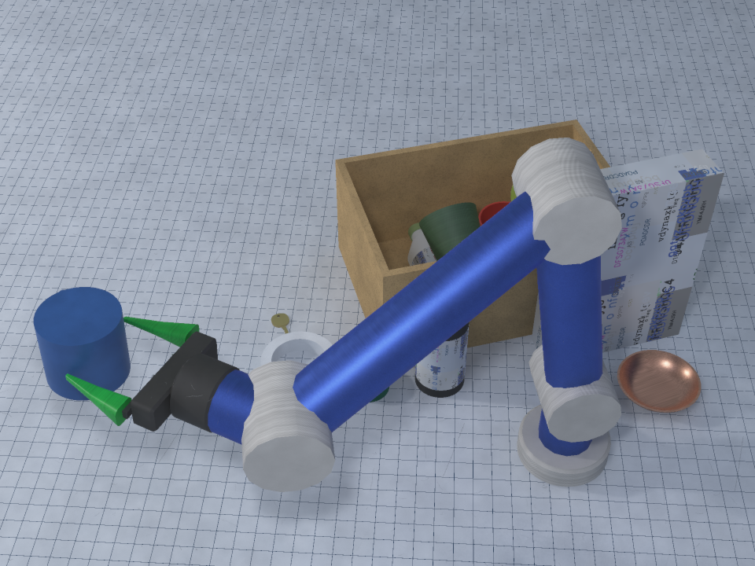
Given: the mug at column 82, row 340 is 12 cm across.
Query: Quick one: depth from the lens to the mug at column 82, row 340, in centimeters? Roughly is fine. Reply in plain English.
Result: The scene depth at the mug at column 82, row 340 is 148 cm.
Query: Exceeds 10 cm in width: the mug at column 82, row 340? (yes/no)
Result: yes
